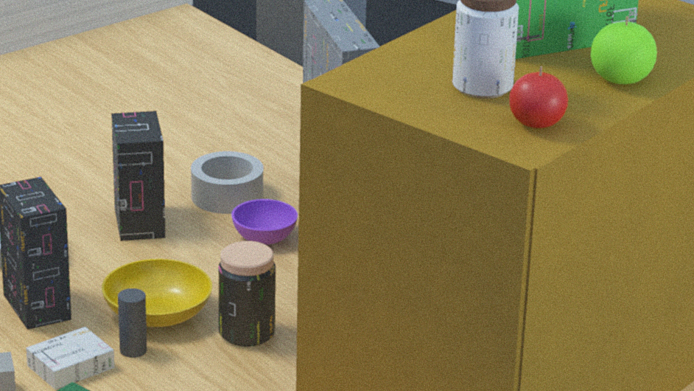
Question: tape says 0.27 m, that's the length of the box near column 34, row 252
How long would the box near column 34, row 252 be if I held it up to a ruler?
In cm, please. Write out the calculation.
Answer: Actual size ≈ 27.0 cm (given)
Answer: 27.0 cm
